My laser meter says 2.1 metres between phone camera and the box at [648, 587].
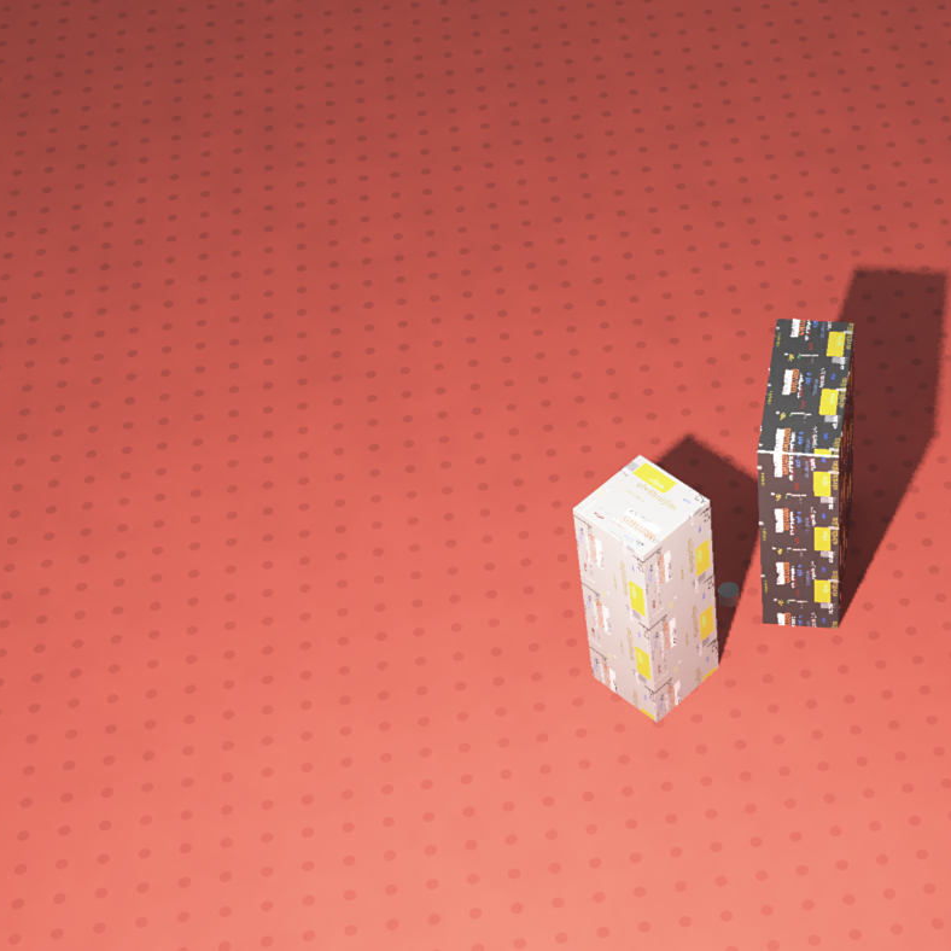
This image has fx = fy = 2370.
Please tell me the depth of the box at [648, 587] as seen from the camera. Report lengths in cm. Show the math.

Distance from the camera: about 210.0 cm (from the question)
Answer: 210.0 cm
